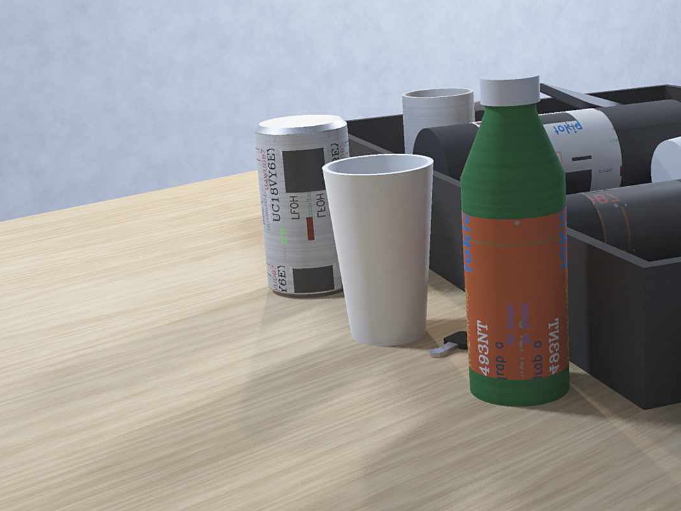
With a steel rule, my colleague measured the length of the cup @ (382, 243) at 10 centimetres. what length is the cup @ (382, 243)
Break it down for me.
True size ~ 10.0 cm (as stated)
There's nothing to calculate: the length is 10.0 cm.
